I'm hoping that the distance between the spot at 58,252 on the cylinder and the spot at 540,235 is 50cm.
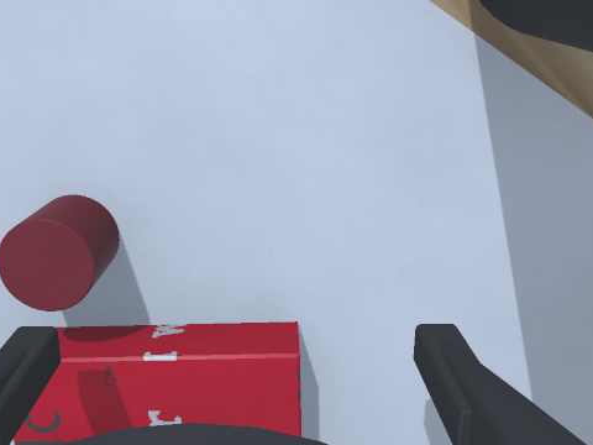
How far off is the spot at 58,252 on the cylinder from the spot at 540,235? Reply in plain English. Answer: Straight-line distance, the spot at 58,252 on the cylinder to the spot at 540,235: 12.9cm.
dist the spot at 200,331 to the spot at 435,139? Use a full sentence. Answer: The straight-line distance between the spot at 200,331 and the spot at 435,139 is 8.4cm.
